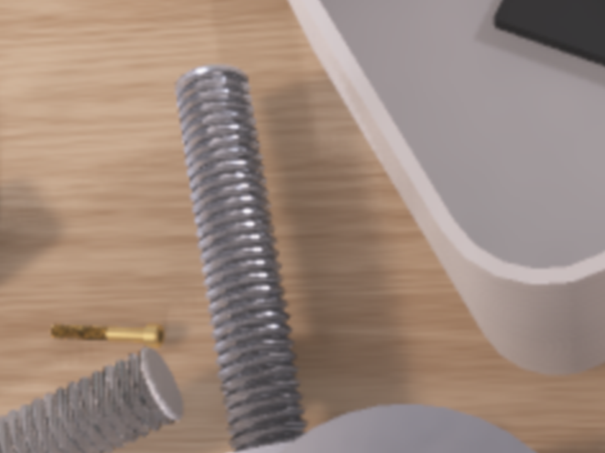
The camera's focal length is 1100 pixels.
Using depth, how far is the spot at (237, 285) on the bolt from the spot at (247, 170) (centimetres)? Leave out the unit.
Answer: 3
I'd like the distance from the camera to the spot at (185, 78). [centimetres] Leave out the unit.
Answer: 29
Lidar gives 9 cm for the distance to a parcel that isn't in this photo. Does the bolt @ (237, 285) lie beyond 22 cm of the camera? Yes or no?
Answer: Yes.
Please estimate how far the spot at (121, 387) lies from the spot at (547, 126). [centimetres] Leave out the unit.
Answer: 13
